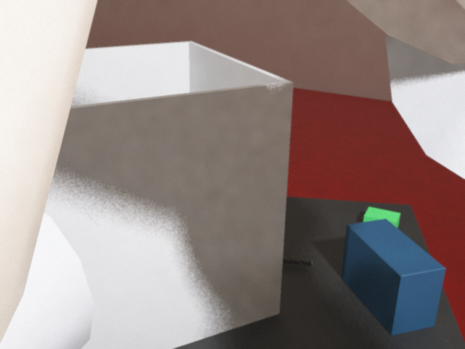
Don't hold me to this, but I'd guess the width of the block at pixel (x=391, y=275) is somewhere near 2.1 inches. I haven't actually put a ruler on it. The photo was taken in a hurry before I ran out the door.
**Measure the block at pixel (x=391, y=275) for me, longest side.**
Around 4.2 inches long.

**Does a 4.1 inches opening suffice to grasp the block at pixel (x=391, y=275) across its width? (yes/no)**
yes

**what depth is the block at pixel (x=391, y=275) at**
18.4 inches from the camera.

